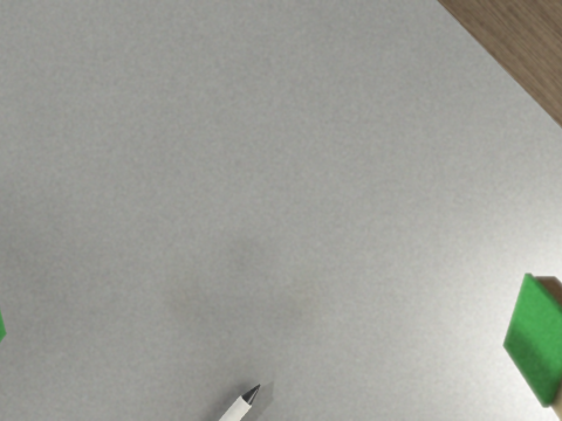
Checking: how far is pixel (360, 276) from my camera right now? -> Roughly 0.252 meters
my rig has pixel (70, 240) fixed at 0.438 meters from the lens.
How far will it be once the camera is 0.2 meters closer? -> 0.238 meters
